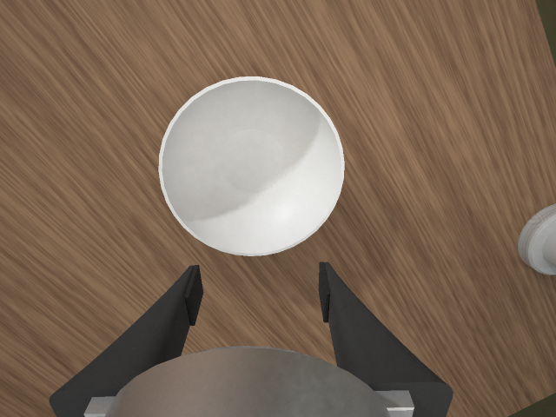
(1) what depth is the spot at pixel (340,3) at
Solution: 31.1 cm
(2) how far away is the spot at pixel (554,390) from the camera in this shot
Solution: 53.2 cm
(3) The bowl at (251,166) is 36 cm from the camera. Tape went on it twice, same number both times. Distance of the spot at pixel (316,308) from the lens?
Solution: 44.1 cm
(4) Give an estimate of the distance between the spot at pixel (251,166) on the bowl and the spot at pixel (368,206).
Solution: 14.2 cm
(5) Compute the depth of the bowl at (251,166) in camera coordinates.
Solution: 36 cm
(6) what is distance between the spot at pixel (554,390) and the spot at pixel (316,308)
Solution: 42.7 cm
